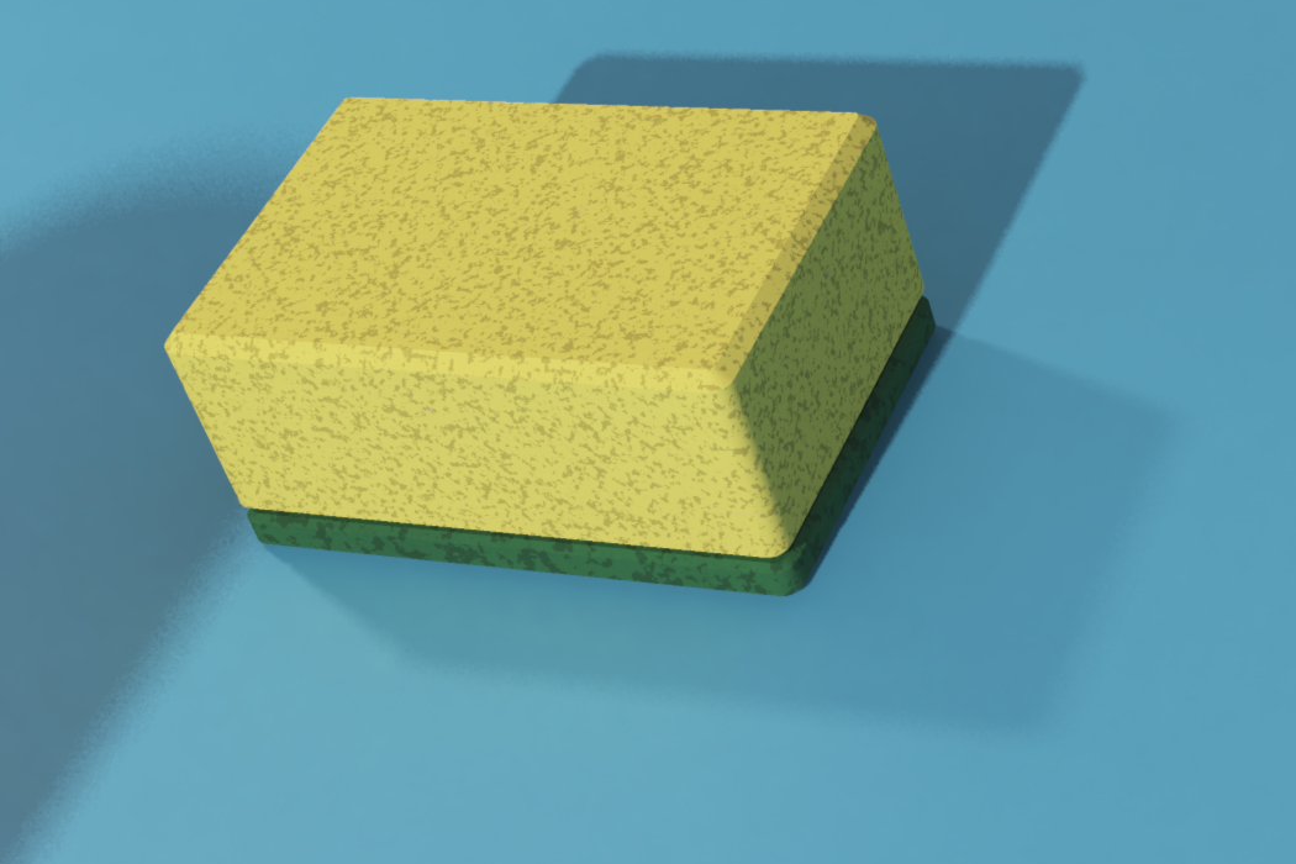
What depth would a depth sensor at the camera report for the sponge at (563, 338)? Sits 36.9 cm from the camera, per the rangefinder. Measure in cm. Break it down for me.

Distance ≈ 36.9 cm (as stated)
There's nothing to calculate: the depth is 36.9 cm.
